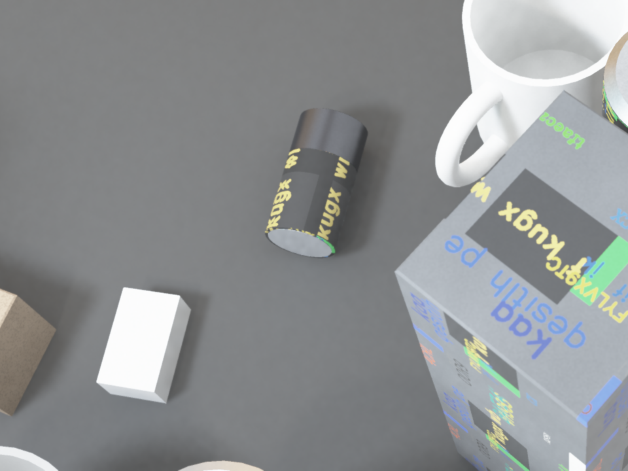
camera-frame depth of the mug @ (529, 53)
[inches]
about 23.6 inches
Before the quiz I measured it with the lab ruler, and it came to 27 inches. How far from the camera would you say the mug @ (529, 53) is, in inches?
27 inches
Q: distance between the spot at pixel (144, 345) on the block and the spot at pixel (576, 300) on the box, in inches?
about 12.4 inches
